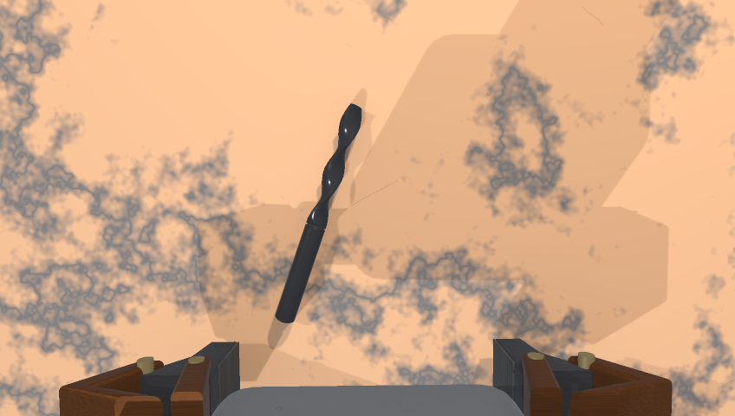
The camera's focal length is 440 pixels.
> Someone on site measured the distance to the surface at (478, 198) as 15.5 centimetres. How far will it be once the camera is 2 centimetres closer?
13.5 centimetres.
